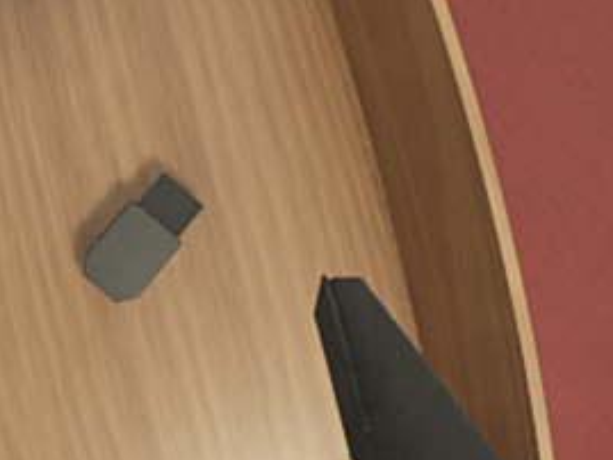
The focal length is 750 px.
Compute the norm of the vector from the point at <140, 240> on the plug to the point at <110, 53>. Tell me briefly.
That's roughly 2.7 in.
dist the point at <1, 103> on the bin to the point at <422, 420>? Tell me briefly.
7.8 in
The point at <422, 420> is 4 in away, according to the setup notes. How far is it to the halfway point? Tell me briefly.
That would be 2 in.
